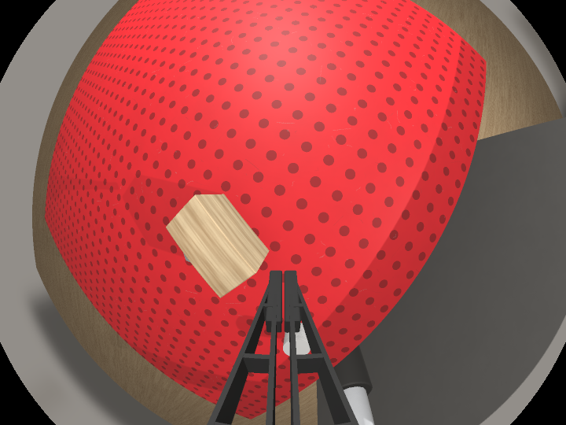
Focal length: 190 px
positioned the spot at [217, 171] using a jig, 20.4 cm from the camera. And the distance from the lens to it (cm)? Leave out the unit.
20.4
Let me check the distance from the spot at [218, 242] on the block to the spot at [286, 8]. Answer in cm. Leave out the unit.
33.1
